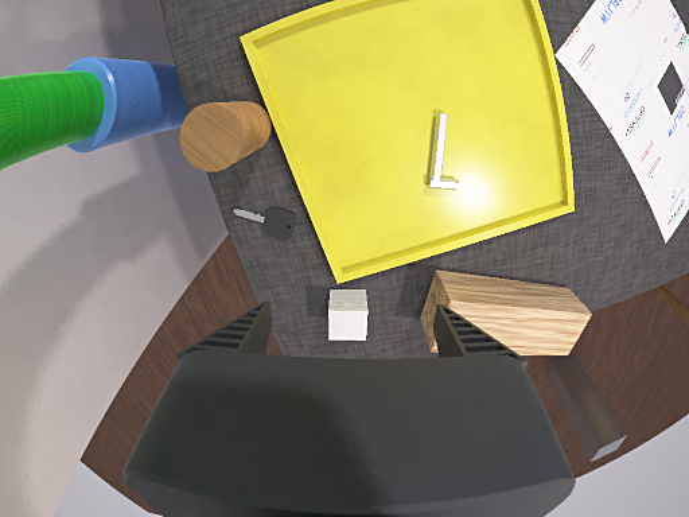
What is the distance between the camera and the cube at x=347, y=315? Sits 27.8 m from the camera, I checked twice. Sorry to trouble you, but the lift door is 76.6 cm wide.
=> I think there's been a mix-up: it looks like 27.8 cm, not 27.8 m.
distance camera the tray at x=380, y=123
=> 23.4 cm
